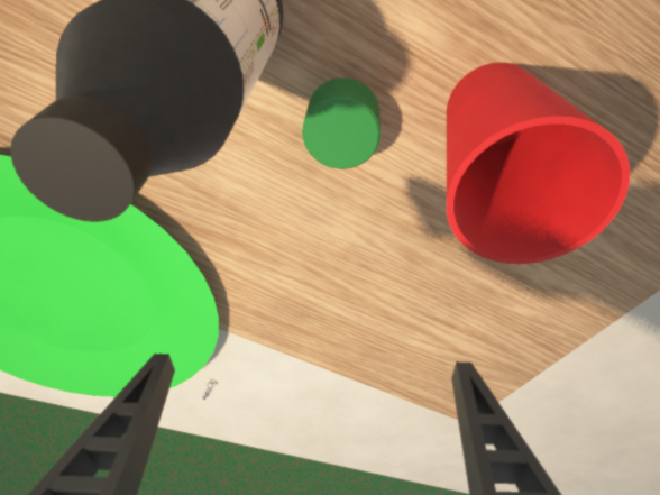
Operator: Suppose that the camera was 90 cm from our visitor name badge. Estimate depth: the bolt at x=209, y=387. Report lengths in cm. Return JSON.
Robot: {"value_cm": 46.2}
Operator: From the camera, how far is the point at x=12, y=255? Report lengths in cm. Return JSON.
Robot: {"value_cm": 36.8}
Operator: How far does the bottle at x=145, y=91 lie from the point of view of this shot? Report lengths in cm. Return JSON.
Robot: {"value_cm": 13.3}
